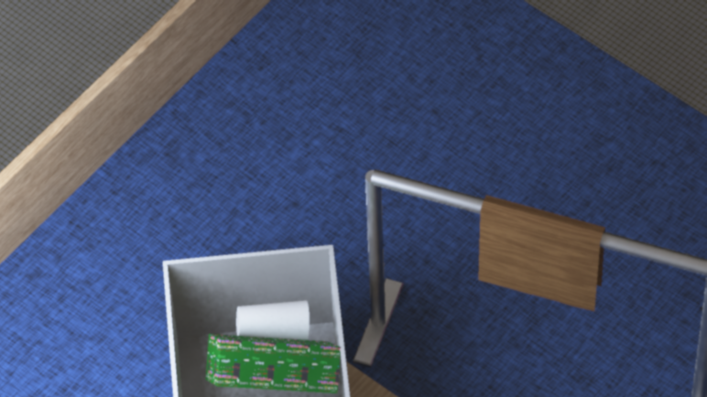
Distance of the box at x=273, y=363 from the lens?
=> 4.87 metres.
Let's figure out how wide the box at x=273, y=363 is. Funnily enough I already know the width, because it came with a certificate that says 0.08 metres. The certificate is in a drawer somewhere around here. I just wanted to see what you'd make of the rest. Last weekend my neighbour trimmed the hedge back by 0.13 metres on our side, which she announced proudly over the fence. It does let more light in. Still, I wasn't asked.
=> 0.08 metres.
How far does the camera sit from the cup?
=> 5.18 metres.
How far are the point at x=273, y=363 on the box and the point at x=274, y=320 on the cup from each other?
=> 0.12 metres.
